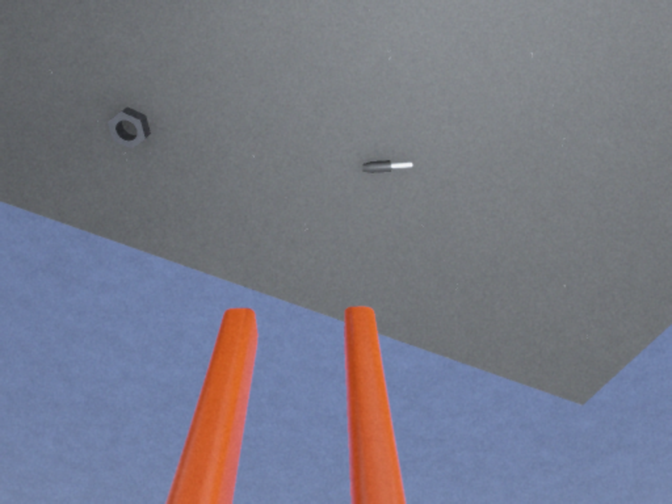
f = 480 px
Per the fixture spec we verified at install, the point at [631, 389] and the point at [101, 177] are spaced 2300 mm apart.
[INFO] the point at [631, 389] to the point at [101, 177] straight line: 2300 mm
